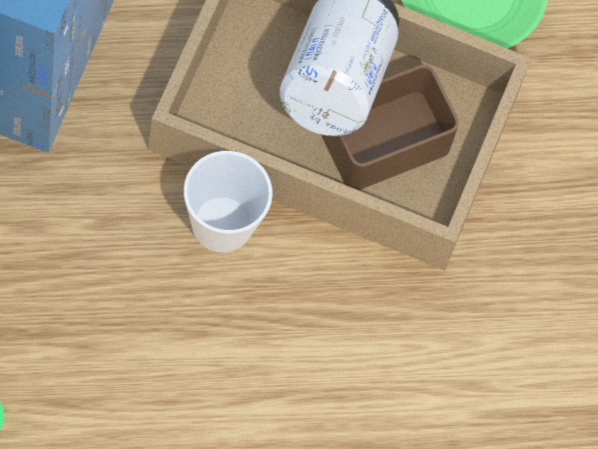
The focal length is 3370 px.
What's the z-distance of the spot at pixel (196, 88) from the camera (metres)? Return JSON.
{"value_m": 3.18}

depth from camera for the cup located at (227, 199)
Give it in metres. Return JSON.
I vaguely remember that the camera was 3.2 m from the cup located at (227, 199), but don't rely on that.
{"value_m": 3.14}

